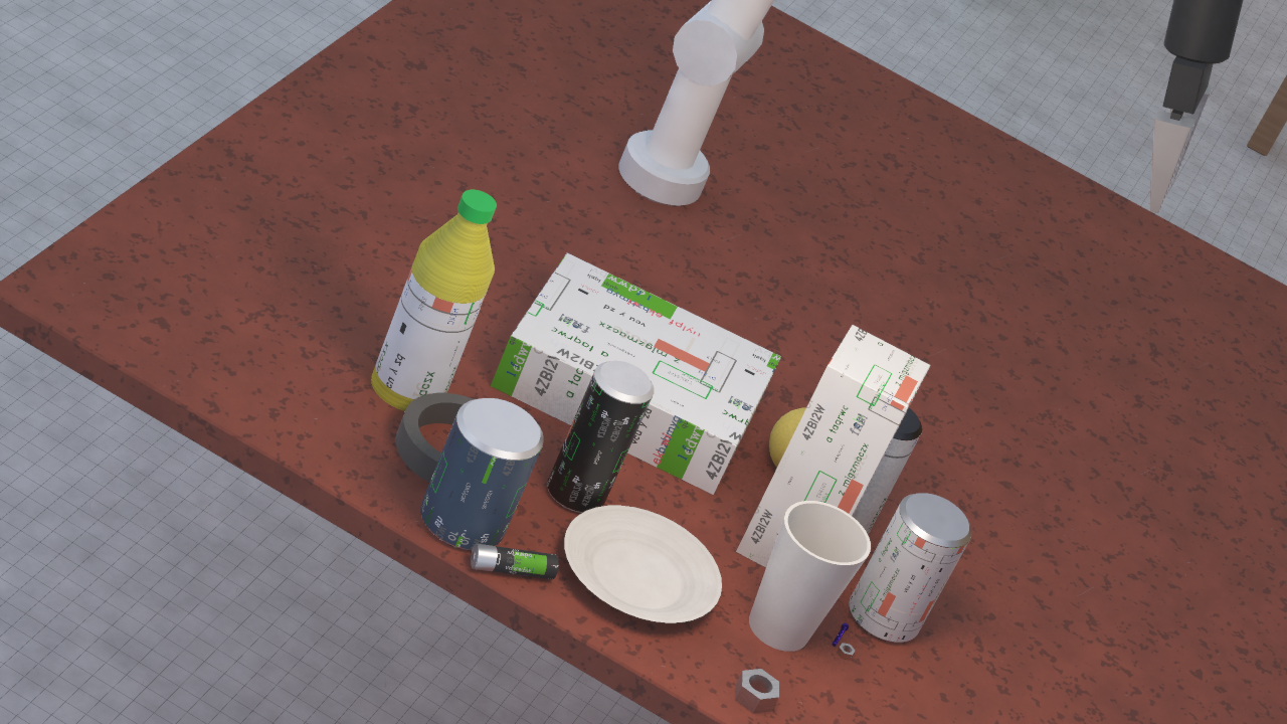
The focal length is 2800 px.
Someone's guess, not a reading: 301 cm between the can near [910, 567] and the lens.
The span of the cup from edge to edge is 7 cm.
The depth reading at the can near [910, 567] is 235 cm.
